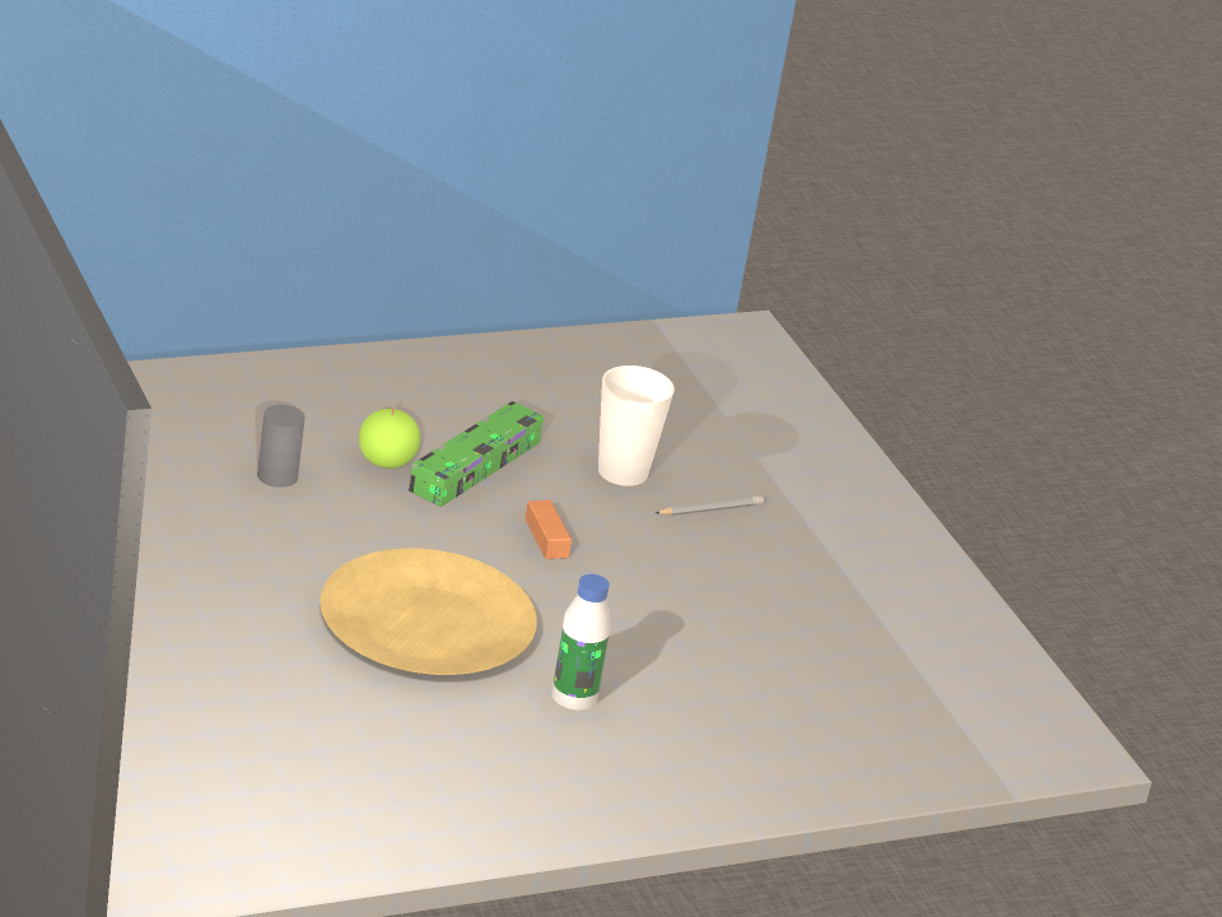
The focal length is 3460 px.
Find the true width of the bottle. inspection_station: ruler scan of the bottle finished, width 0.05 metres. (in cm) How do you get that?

True size = 5.0 cm, as given
So the width is 5.0 cm.
